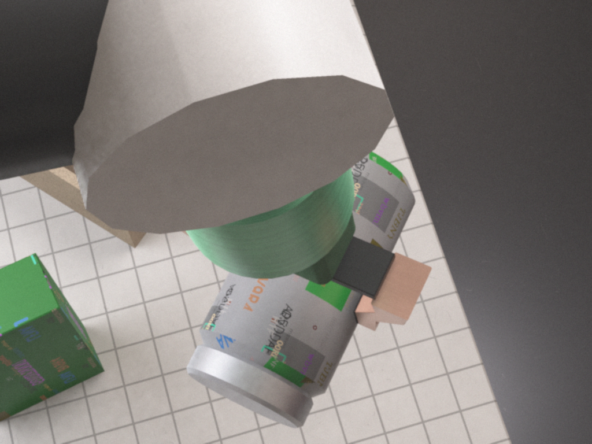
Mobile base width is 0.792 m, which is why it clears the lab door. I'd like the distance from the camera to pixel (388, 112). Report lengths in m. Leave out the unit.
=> 0.279
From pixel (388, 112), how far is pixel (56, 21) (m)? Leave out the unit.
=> 0.084
